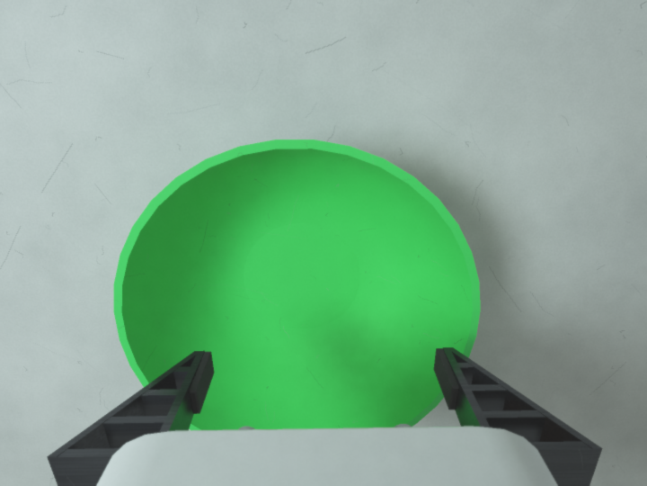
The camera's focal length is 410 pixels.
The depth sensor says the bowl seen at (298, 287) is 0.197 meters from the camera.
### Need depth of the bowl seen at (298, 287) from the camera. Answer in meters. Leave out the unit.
0.197

